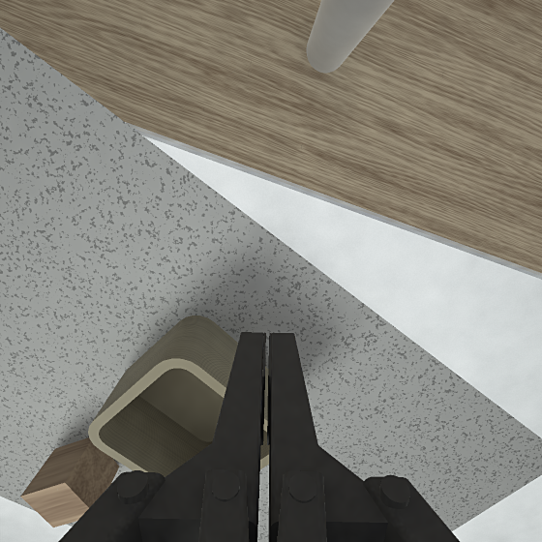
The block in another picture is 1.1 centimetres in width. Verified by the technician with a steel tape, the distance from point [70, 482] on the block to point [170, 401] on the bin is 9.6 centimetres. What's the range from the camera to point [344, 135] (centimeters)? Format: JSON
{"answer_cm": 76}
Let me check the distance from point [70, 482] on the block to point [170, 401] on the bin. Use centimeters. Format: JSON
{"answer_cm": 9.6}
